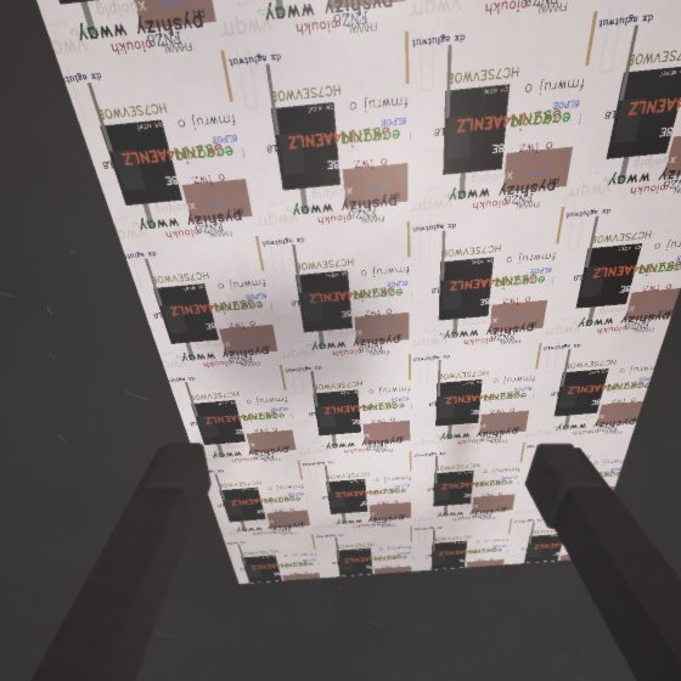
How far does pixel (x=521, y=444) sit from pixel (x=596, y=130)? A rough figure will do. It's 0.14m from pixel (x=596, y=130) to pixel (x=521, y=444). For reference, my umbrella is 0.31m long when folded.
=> 0.14m
